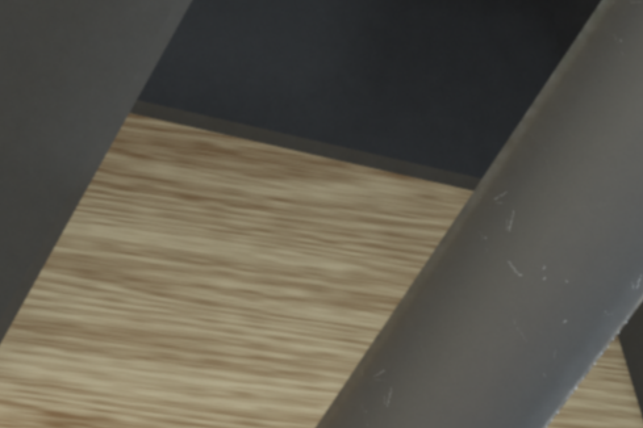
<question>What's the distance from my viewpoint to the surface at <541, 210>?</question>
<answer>approx. 35.9 inches</answer>
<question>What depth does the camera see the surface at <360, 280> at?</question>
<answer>approx. 95.3 inches</answer>
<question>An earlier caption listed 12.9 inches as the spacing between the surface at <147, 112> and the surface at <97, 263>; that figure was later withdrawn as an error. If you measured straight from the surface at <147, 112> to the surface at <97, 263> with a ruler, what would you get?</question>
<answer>approx. 6 inches</answer>
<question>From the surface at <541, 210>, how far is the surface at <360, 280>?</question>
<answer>approx. 59.5 inches</answer>
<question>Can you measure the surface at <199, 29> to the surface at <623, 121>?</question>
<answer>approx. 64 inches</answer>
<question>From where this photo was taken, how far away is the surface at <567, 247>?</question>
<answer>approx. 35.9 inches</answer>
